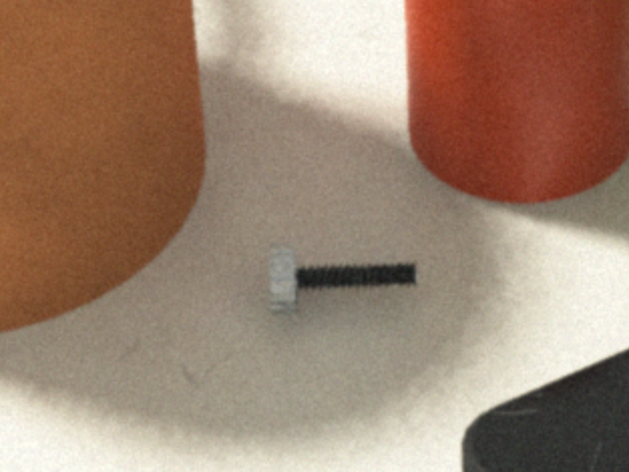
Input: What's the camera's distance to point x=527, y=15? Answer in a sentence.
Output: That's 51.5 centimeters.
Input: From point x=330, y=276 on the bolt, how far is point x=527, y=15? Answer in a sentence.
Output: It comes to 5.6 centimeters.
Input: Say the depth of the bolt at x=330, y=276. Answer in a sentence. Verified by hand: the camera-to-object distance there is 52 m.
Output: It looks closer to 52.4 centimeters, so I'd double-check that 52 m.
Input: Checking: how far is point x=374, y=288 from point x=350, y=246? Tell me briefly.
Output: Around 1.2 centimeters, point to point.
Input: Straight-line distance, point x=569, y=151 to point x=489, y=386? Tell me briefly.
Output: Straight line: 4.9 centimeters.
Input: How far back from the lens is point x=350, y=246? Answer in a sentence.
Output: I'd estimate 54 centimeters.
